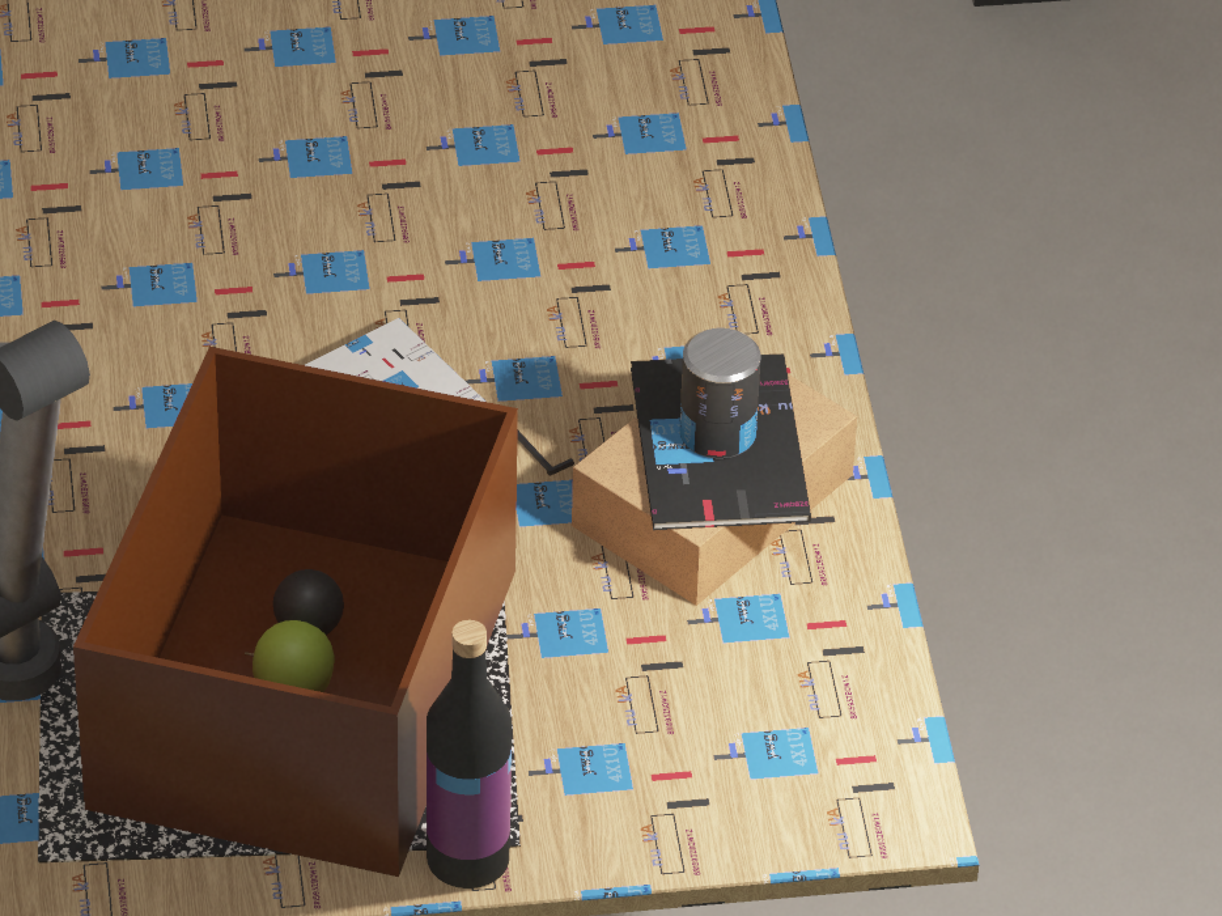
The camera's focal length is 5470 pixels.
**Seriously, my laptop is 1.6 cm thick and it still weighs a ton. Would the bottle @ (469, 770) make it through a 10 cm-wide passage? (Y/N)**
Y.

